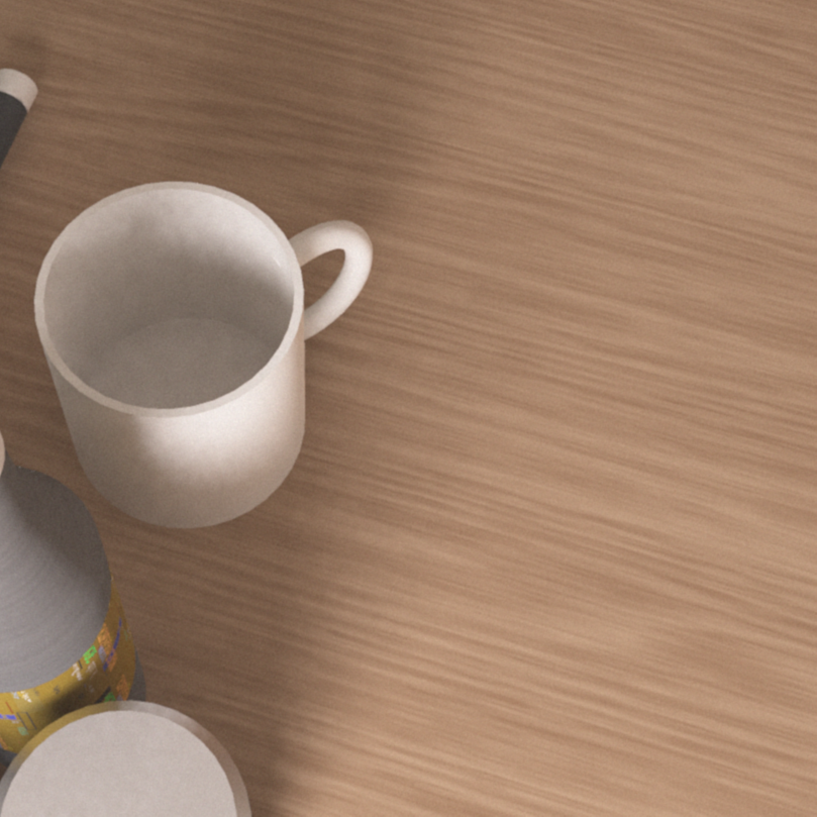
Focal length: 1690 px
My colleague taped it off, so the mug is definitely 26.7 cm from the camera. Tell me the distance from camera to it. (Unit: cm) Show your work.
Distance = 26.7 cm (as stated)
No estimate is needed, so the answer is 26.7 cm.
